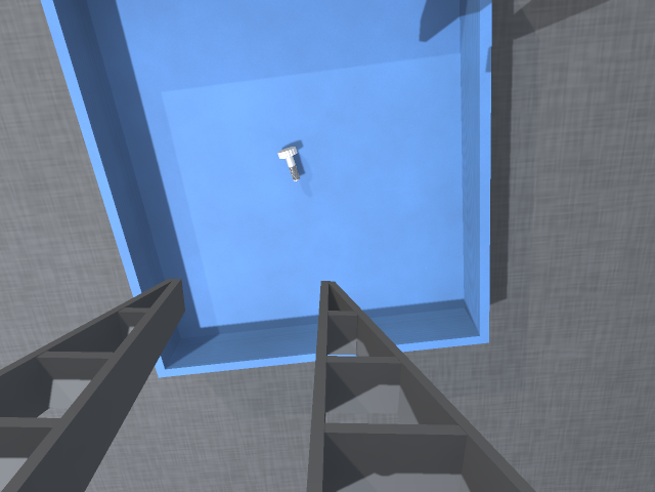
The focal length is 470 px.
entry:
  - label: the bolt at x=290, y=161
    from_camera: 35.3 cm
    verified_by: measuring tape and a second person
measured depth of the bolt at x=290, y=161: 35.3 cm.
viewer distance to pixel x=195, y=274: 39.9 cm.
